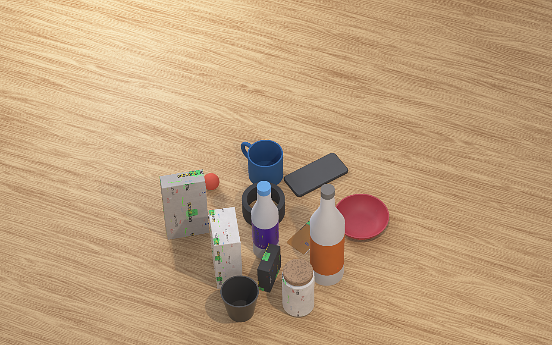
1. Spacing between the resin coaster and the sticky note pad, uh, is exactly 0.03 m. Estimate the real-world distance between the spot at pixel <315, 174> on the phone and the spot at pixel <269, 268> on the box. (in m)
0.34
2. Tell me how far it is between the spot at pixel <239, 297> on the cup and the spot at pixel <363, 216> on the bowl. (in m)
0.36
